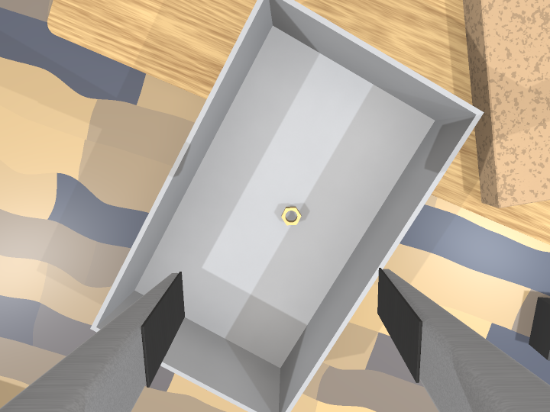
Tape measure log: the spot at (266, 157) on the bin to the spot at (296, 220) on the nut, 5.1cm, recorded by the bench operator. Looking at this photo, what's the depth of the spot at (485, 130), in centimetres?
About 25.8cm.
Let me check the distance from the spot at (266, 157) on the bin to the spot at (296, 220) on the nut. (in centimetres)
5.1cm.
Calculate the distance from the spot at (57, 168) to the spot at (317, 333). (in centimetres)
About 23.1cm.
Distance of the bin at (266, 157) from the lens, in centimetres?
About 27.9cm.
